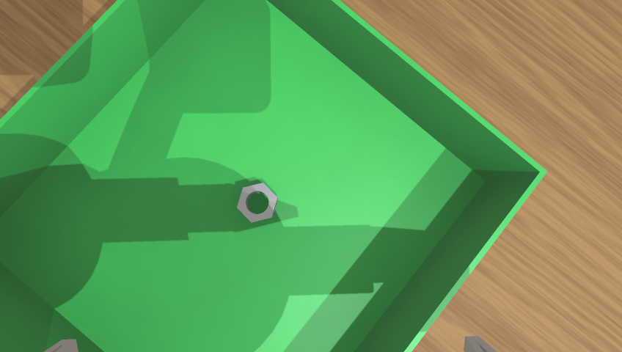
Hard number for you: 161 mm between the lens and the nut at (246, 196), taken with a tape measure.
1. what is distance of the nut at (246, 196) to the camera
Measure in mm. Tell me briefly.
The camera depth at the nut at (246, 196) is 161 mm.
